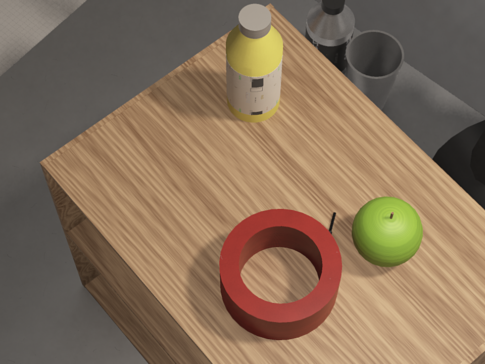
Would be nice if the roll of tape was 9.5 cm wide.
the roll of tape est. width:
10.9 cm
